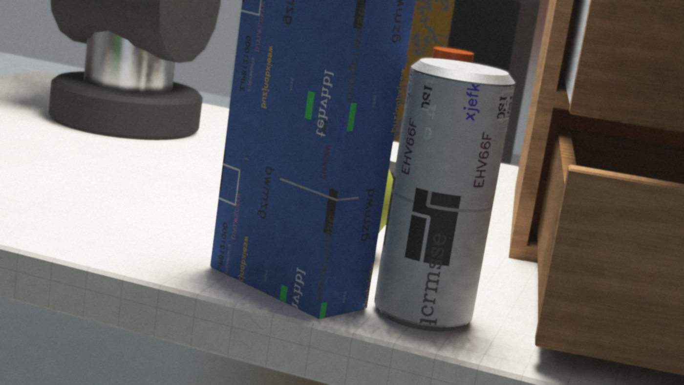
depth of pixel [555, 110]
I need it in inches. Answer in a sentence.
The range from the camera to pixel [555, 110] is 36.8 inches.
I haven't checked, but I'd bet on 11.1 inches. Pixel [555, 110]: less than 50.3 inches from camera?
Yep
